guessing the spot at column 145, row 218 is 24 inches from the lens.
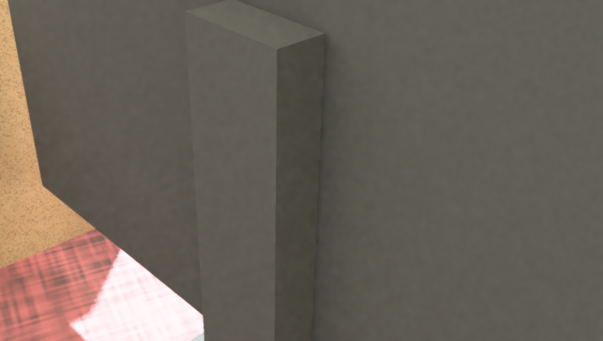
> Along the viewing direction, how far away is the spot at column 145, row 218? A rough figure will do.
The spot at column 145, row 218 has a depth from the camera of 18 inches.
